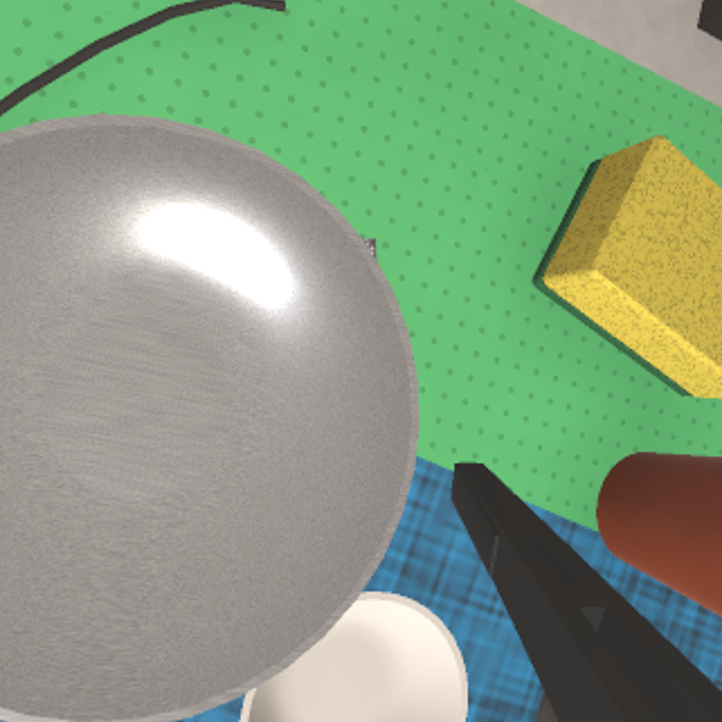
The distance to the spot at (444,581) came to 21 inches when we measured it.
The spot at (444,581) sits 21 inches from the camera.
